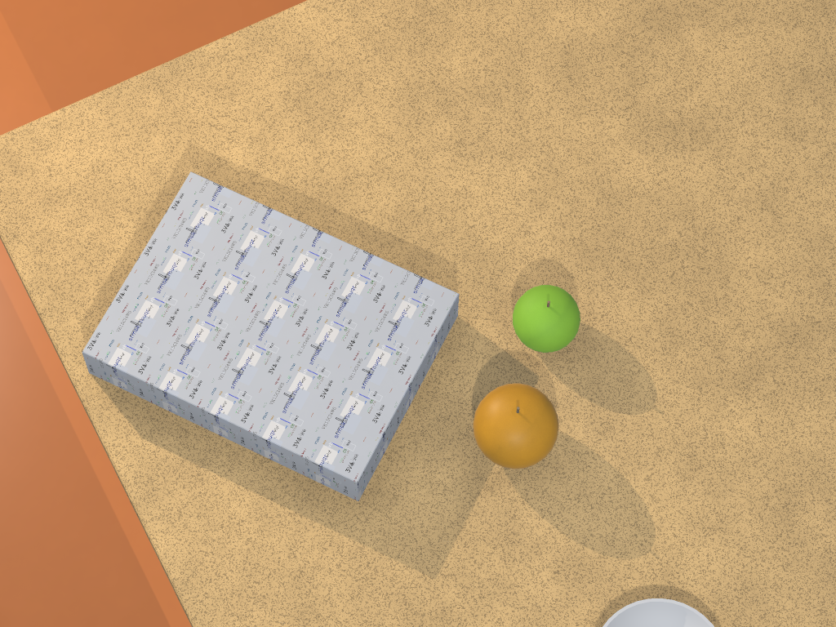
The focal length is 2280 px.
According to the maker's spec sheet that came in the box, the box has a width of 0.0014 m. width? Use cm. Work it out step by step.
0.0014 m can't be right, so I'll go by the picture.
Distance ≈ 215.0 cm
Edge pixels: (134, 266), (413, 399)
Apparent size = √((413 - 134)² + (399 - 266)²) = 309 px
Actual size = distance × apparent size / focal length = 215.0 × 309 / 2280 = 29.1 cm
